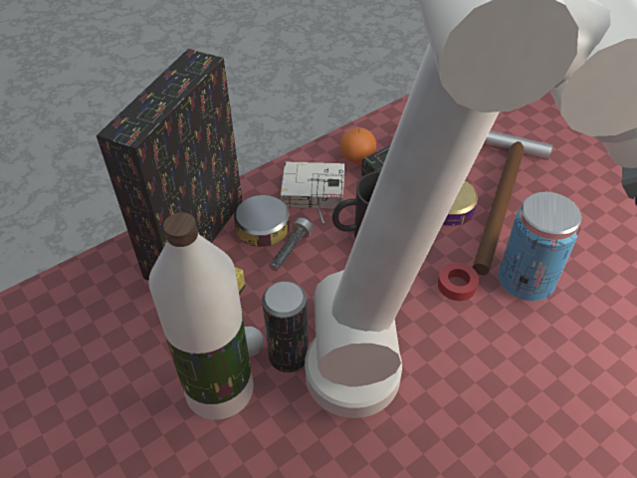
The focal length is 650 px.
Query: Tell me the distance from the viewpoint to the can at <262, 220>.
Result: 99.4 centimetres
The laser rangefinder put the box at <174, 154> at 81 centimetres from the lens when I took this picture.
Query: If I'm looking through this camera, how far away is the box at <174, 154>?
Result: 81 centimetres
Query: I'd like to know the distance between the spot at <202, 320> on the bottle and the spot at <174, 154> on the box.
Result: 25.7 centimetres
